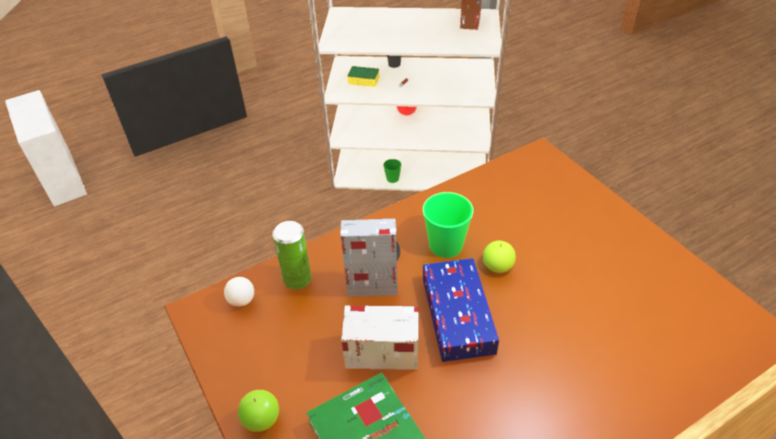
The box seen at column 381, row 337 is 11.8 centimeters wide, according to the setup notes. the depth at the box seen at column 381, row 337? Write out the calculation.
Physical size = 11.8 cm (given)
Edges: (342, 337), (417, 338)
Size in the image = √((417 − 342)² + (338 − 337)²) = 75 px
Focal length ≈ 640 px
Depth = focal length × physical size / size in the image = 640 × 11.8 / 75 = 100.7 cm
